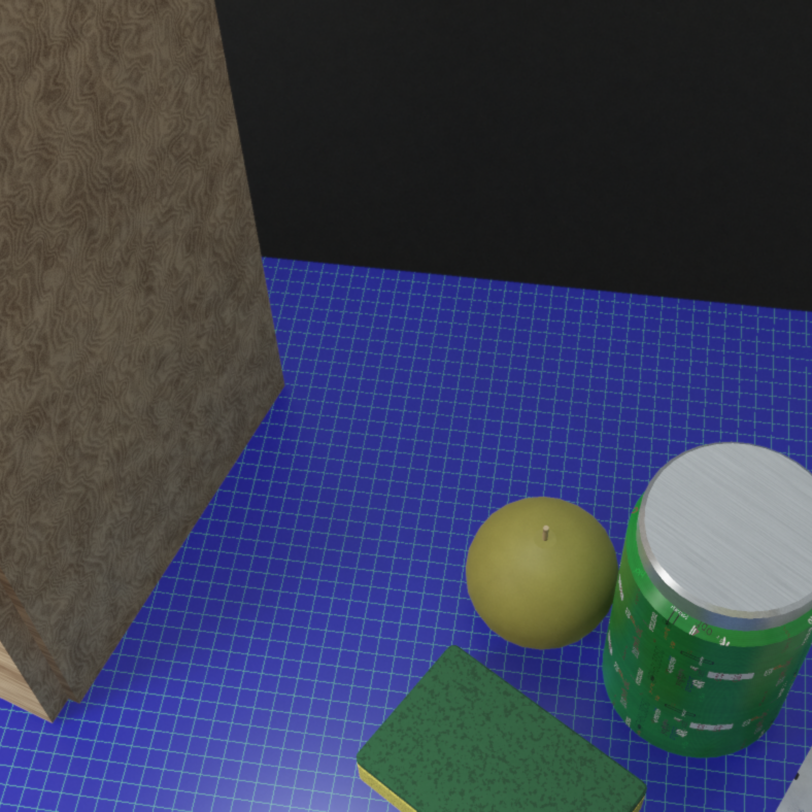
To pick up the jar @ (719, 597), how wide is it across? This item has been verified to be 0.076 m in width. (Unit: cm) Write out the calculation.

True span = 7.6 cm (your figure)
Answer: 7.6 cm
